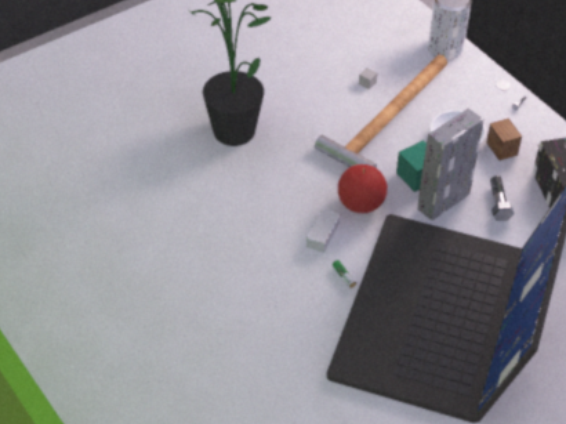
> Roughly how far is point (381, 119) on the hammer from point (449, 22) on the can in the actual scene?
Just about 0.23 m.
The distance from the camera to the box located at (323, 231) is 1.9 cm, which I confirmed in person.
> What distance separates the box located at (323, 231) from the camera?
That 1.9 cm doesn't fit this picture. I'd estimate 1.94 m.
